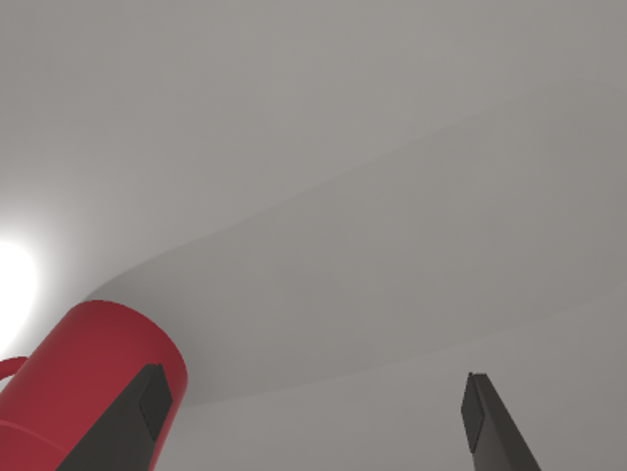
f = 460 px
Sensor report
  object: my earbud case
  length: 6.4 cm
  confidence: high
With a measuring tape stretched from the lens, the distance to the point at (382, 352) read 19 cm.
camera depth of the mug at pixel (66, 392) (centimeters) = 14.1
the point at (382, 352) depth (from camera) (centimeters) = 19
